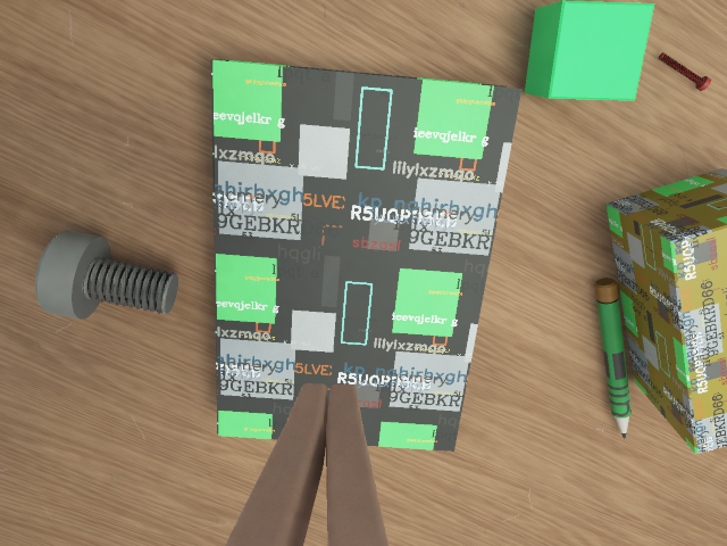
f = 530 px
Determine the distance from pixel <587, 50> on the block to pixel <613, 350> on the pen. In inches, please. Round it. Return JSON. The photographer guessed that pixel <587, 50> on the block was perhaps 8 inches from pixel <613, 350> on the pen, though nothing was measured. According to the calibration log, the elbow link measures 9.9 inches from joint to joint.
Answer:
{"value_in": 6}
